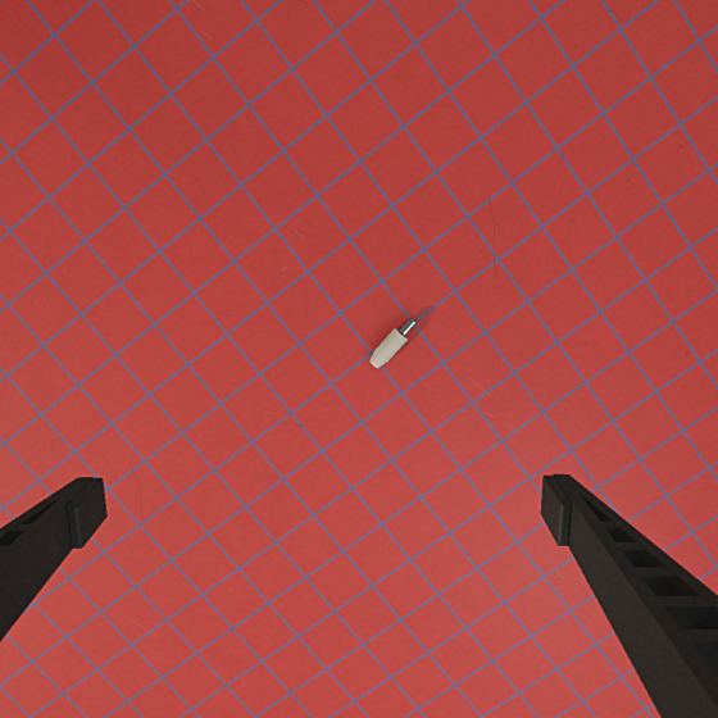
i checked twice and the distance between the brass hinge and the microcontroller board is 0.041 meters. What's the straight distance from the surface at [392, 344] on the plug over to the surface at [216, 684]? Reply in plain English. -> About 0.253 meters apart.
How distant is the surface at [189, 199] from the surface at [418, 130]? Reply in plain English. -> Around 0.131 meters.
